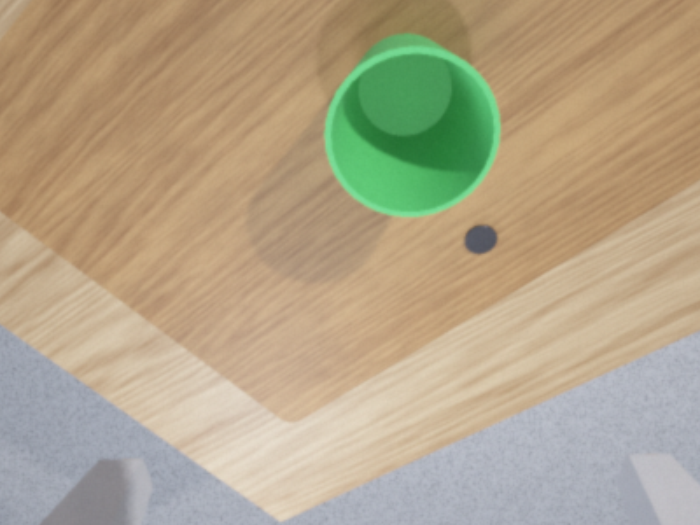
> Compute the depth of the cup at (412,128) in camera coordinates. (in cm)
37.9 centimeters.
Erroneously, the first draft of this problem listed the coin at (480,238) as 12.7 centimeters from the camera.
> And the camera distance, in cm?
42.2 centimeters.
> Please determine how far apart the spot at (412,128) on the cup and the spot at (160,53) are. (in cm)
14.9 centimeters.
